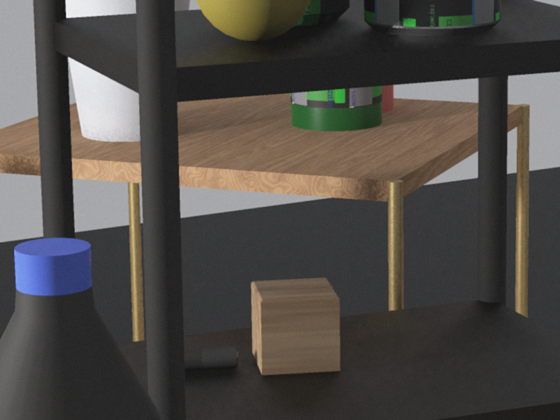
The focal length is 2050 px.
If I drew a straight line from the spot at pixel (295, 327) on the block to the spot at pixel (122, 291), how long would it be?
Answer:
Approximately 428.7 centimetres
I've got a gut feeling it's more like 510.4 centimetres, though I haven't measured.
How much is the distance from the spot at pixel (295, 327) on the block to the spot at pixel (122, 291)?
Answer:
Approximately 428.7 centimetres
